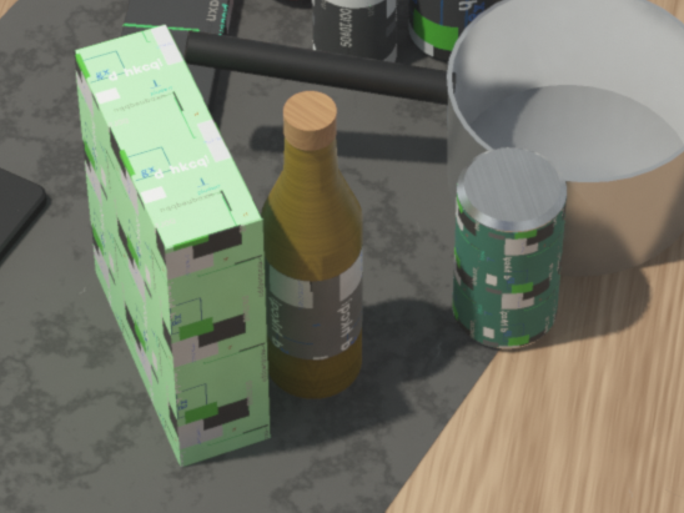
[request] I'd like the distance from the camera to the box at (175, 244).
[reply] About 1.59 m
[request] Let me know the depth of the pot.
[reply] About 1.94 m
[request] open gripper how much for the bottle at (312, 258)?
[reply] About 0.06 m
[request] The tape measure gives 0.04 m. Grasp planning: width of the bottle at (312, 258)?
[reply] 0.04 m
